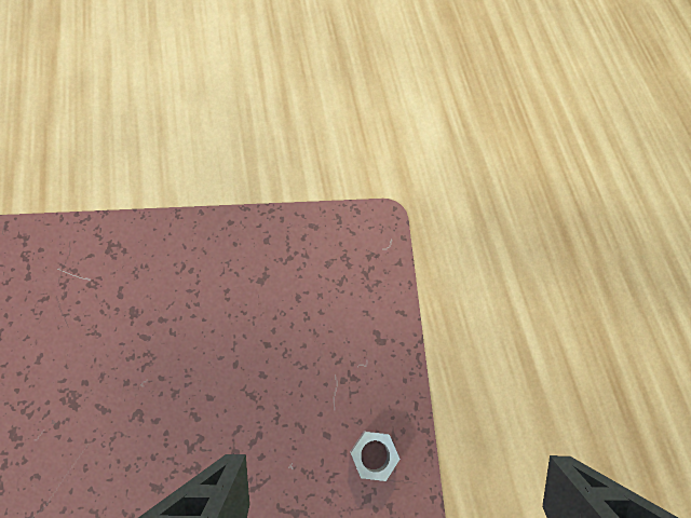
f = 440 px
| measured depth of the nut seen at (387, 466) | 16.5 centimeters |
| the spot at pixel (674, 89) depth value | 24 centimeters |
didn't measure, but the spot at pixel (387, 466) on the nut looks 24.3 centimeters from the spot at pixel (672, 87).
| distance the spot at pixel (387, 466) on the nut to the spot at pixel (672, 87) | 24.6 centimeters |
